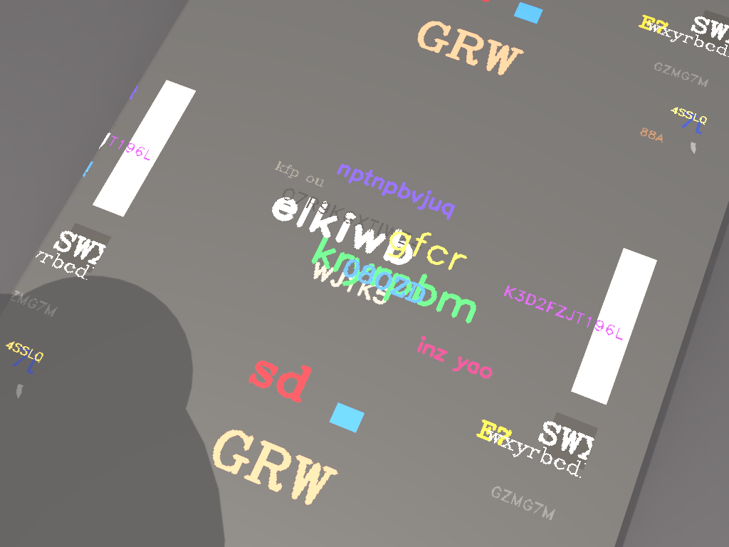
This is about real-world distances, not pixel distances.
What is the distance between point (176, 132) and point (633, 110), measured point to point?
112 millimetres

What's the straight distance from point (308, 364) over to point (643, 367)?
74 millimetres

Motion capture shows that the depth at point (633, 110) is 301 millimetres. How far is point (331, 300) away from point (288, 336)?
13 millimetres

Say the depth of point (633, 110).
301 millimetres

